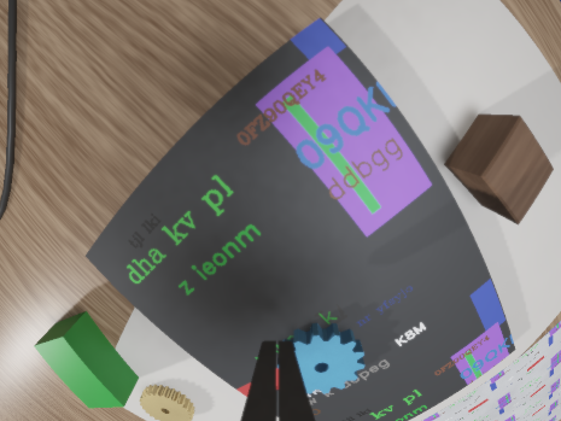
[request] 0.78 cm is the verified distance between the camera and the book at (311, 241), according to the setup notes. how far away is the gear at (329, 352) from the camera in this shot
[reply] 13.4 cm.
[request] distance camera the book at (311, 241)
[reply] Roughly 12.8 cm. The 0.78 cm figure must have the wrong number or unit.
